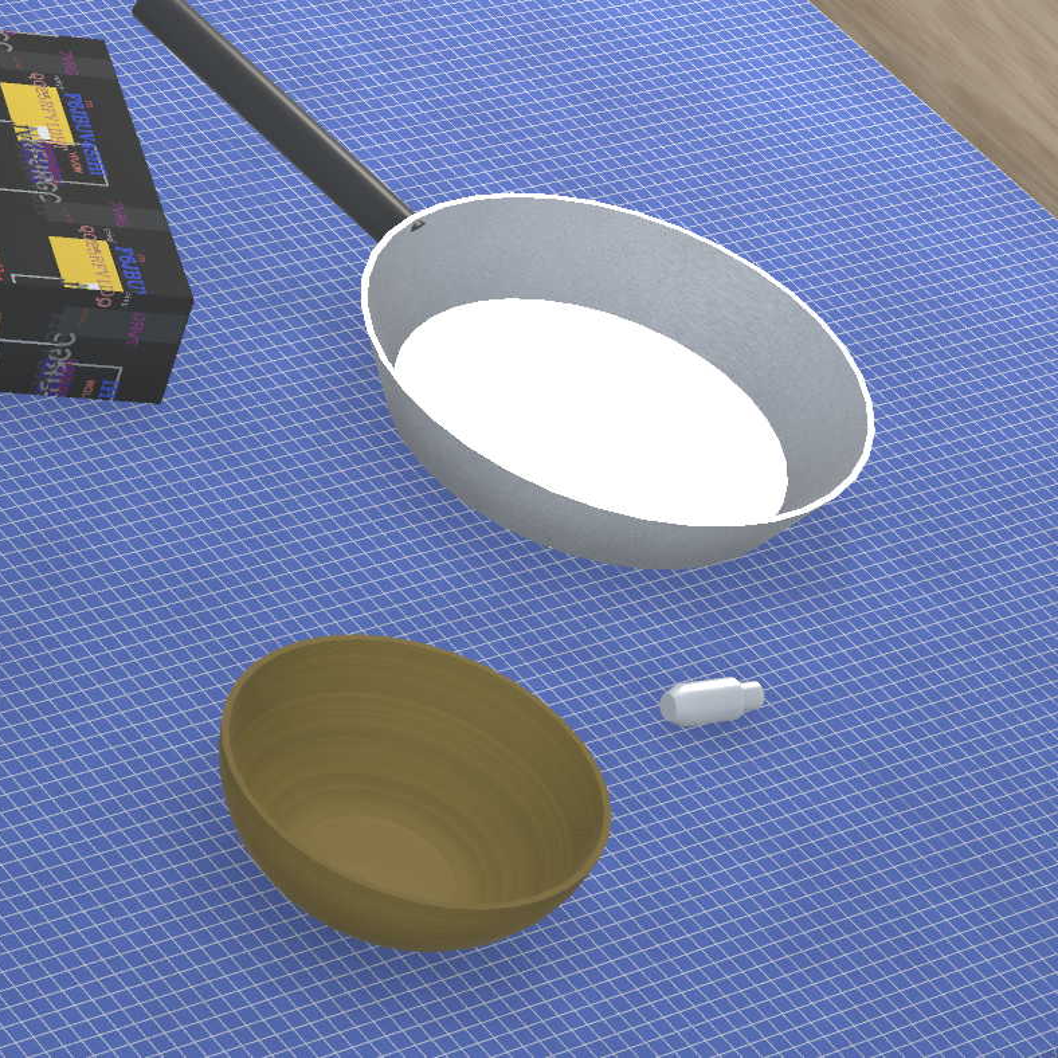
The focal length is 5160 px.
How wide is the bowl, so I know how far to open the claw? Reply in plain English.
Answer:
Looks like 0.16 meters.
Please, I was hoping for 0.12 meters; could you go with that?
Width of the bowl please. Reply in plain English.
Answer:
0.16 meters, roughly.
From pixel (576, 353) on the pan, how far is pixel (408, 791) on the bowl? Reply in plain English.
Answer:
Estimated: 0.35 meters.
